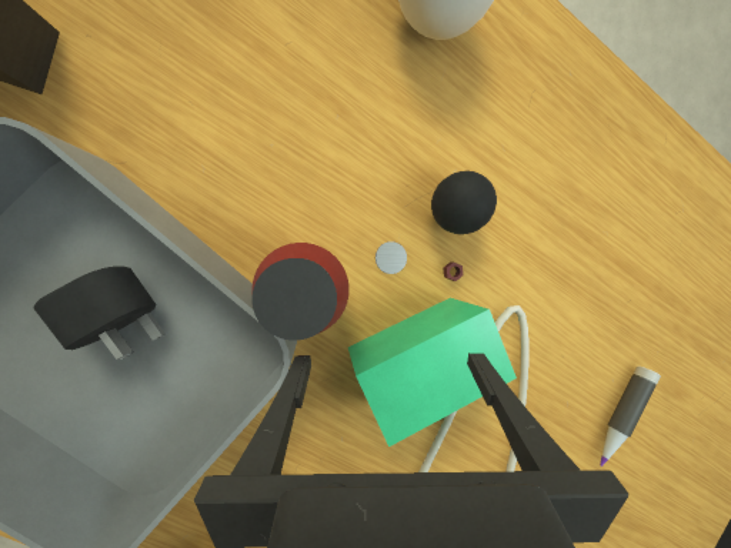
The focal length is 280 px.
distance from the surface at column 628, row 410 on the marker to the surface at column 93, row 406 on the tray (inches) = 15.9
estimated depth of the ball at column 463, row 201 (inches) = 6.9
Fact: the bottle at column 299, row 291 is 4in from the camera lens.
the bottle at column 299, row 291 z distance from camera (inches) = 4
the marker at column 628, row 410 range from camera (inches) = 9.3
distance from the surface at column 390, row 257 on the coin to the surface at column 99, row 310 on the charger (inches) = 6.9
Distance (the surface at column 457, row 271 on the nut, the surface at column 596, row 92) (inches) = 7.4
